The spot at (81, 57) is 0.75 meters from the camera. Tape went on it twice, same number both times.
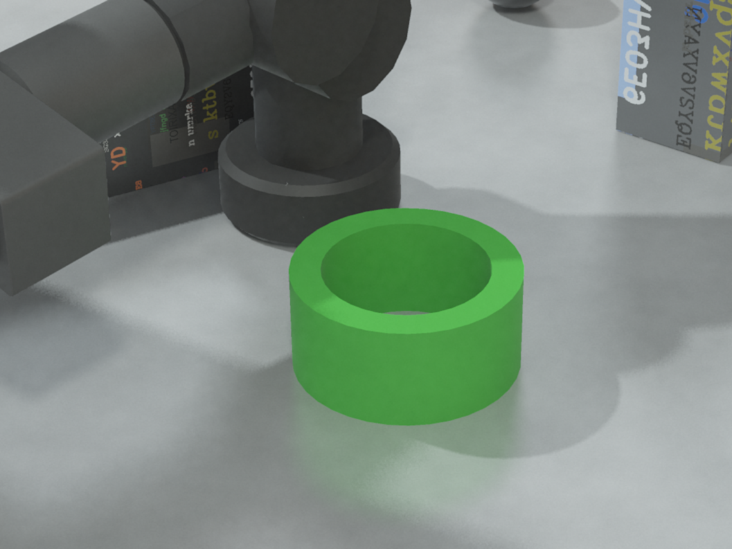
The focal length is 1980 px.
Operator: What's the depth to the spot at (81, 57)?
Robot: 0.75 meters
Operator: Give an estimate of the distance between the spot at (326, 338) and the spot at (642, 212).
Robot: 0.208 meters
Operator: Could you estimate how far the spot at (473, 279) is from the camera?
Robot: 0.817 meters
